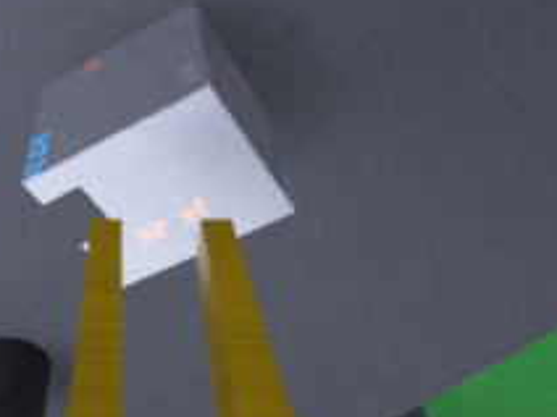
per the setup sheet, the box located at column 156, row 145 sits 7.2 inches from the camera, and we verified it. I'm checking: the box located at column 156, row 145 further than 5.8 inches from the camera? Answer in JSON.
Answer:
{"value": true}
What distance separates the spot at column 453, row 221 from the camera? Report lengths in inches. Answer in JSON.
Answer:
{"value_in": 12.2}
